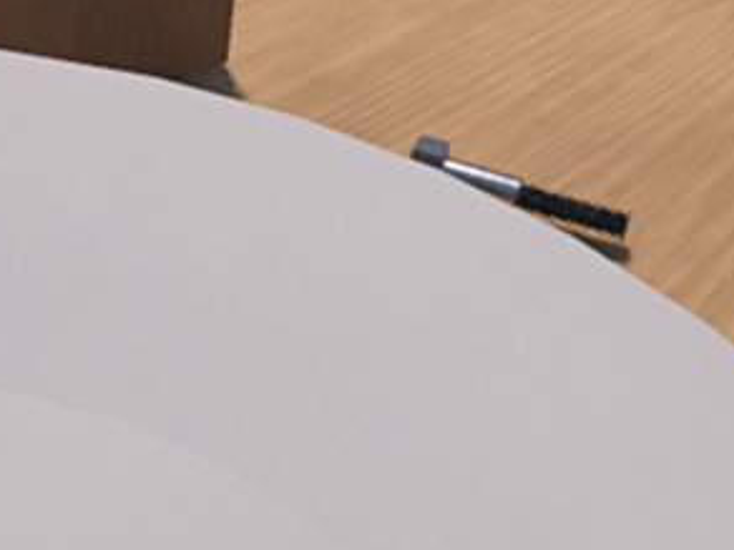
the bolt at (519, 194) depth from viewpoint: 24.6 cm.
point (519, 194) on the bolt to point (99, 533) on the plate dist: 10.3 cm.
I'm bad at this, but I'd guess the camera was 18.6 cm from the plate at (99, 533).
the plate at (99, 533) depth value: 17.4 cm.
